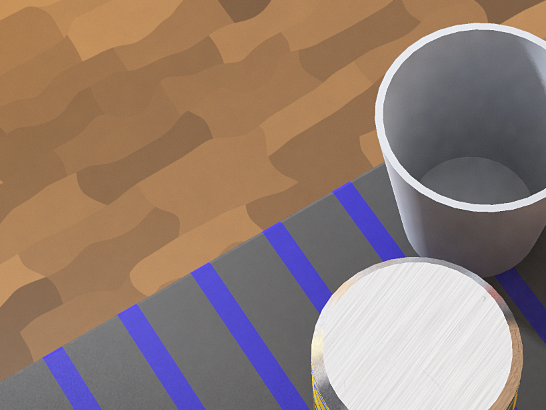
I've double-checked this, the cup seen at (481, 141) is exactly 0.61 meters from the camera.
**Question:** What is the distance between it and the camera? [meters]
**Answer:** 0.61

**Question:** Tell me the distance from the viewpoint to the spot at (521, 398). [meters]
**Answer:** 0.581

